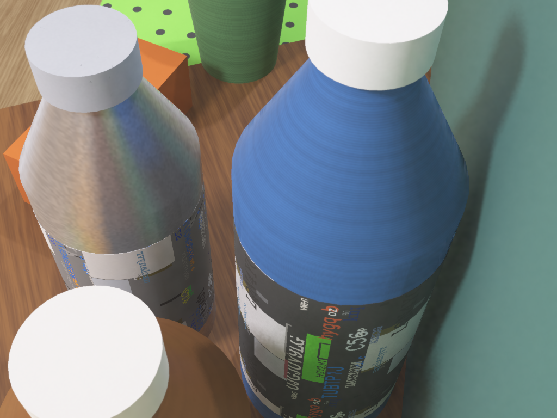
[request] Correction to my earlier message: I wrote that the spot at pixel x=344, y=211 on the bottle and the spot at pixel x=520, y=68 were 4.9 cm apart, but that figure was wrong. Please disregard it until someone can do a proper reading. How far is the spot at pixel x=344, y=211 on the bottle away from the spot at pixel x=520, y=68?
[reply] About 5.7 cm
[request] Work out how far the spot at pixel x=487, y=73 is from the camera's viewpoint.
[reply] About 21.8 cm
